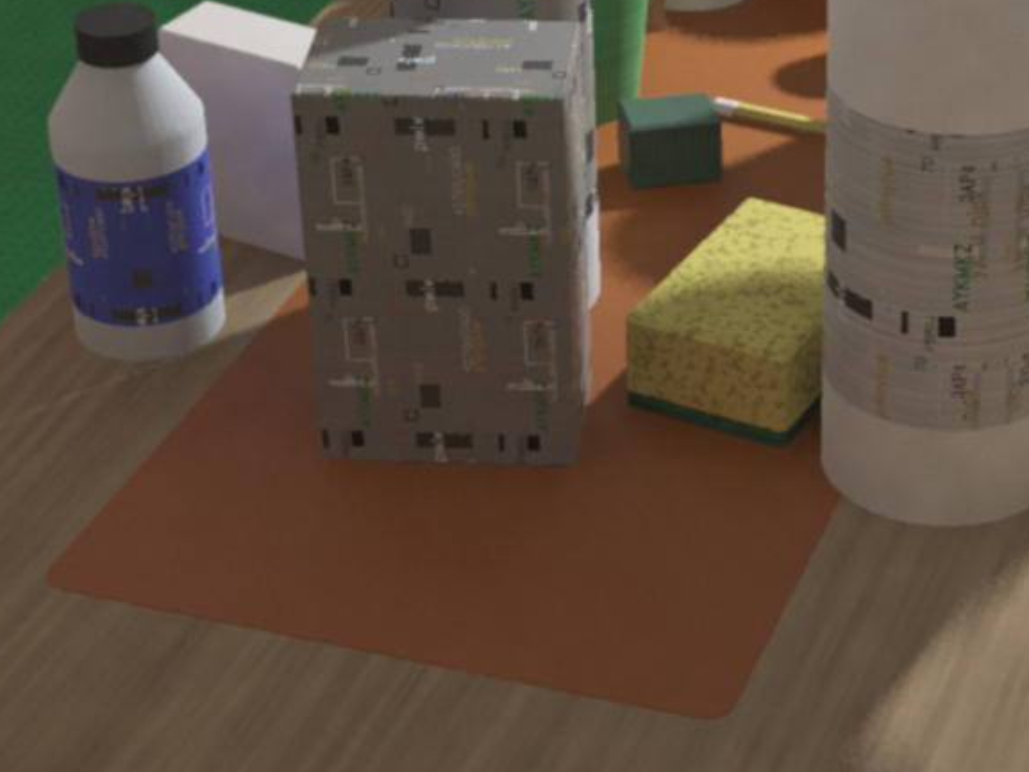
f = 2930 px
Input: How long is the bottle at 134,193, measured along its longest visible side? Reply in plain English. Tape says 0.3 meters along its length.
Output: 0.3 meters end to end.
